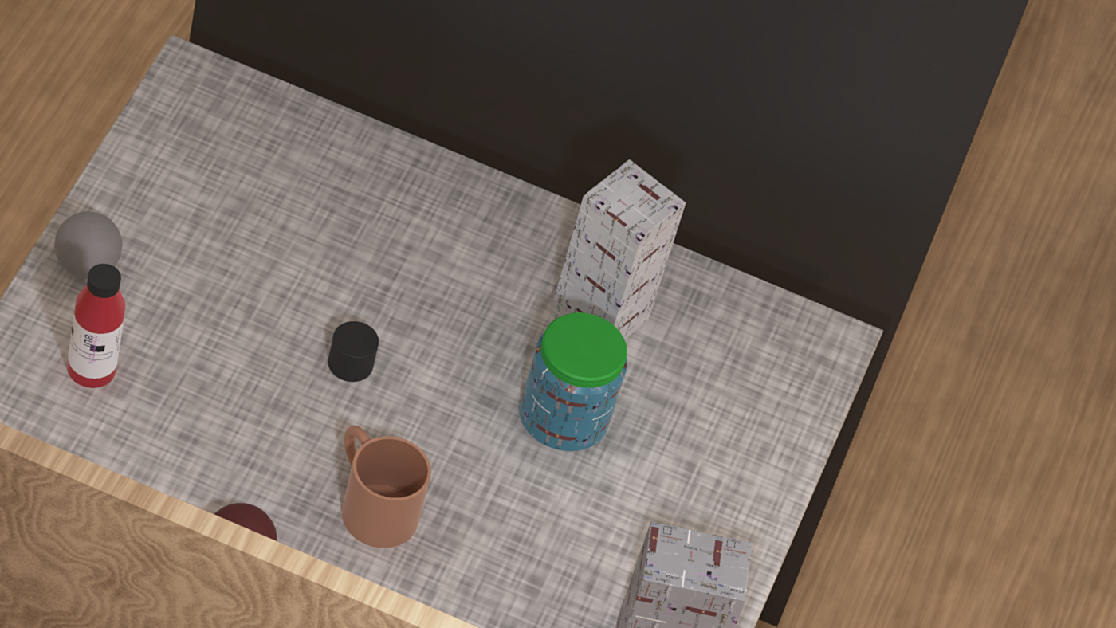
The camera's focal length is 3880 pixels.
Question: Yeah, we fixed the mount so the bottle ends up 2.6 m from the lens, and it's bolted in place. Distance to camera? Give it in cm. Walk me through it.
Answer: Depth ≈ 260.0 cm (as stated)
Answer: 260.0 cm
